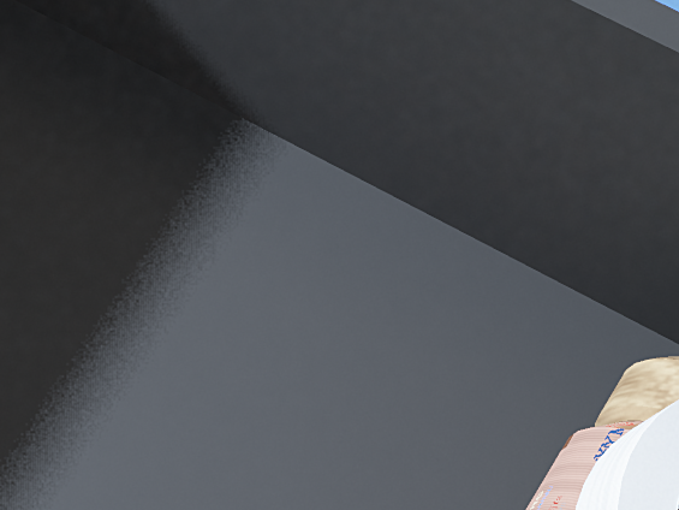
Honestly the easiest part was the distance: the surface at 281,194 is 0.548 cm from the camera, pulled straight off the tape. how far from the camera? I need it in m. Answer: Roughly 0.548 m. The 0.548 cm figure must have the wrong number or unit.
